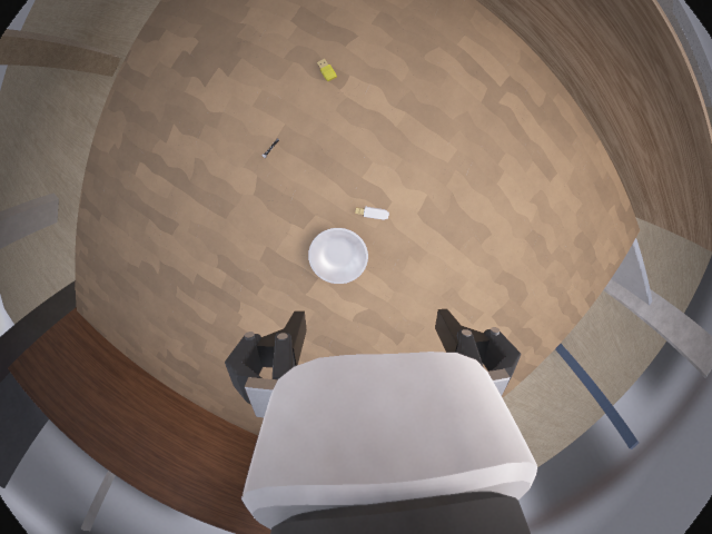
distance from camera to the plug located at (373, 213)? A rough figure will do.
Roughly 36 centimeters.

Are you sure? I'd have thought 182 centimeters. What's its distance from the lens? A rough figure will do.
Its depth is about 36 centimeters.

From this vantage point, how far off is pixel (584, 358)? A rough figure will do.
156 centimeters from the camera.

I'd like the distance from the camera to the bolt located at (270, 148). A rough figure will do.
Somewhere near 32 centimeters.

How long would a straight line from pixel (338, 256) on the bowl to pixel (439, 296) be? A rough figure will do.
My estimate is 18 centimeters.

